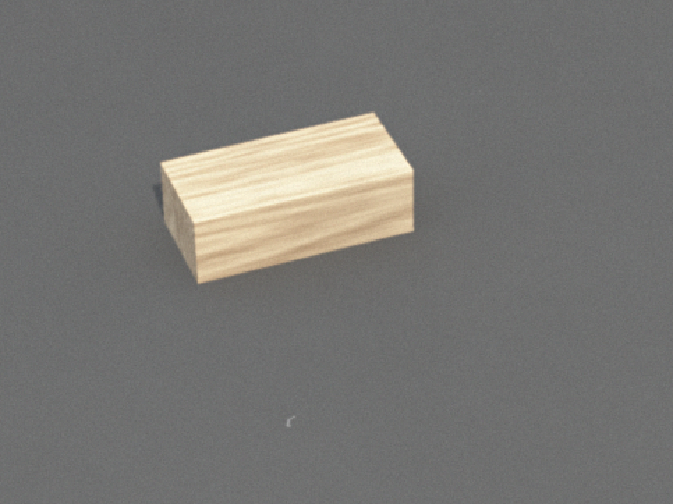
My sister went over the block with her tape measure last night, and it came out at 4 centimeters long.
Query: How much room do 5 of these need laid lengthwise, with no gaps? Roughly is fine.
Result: 20 centimeters.
